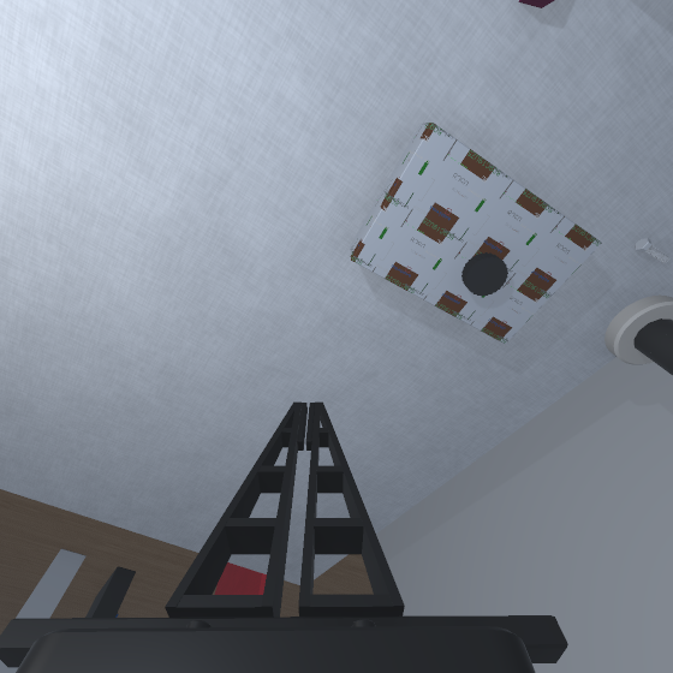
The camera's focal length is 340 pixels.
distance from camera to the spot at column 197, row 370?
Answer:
465 millimeters.
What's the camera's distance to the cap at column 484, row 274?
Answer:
329 millimeters.
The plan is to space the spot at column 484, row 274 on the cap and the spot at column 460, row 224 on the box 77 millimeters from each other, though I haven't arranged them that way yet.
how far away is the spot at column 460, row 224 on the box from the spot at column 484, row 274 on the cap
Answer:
54 millimeters.
